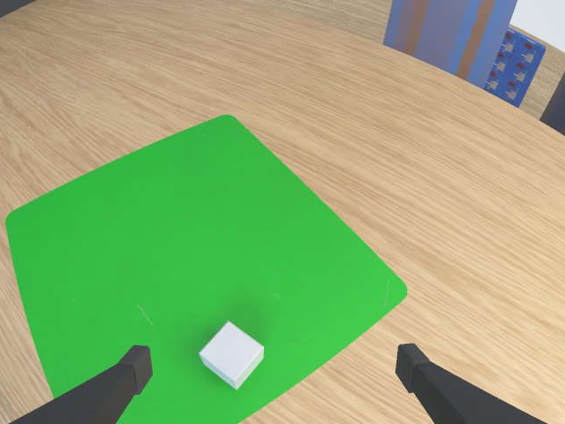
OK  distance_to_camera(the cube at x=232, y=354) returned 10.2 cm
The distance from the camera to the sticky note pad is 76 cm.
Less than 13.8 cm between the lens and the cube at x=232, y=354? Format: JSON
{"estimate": true}
